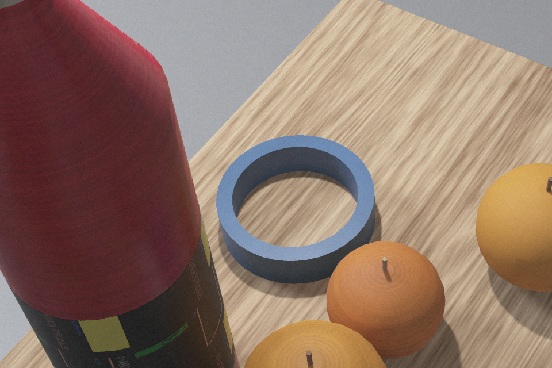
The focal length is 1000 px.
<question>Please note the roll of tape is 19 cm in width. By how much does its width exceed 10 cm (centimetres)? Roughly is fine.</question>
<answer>9 cm.</answer>
